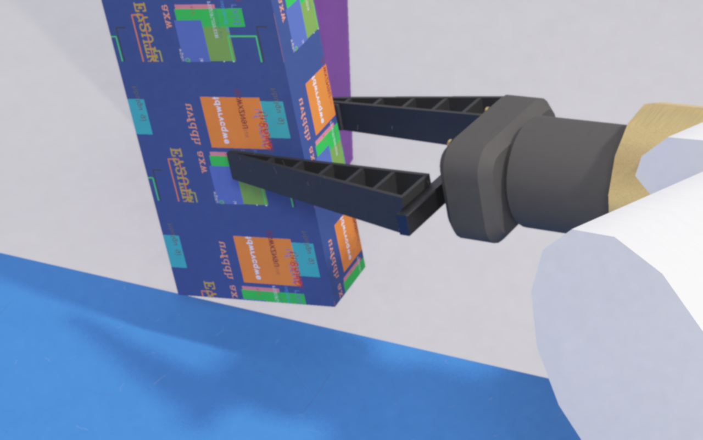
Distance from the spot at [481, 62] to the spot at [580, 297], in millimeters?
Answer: 2263
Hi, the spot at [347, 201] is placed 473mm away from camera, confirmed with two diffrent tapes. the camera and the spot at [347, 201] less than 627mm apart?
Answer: Yep
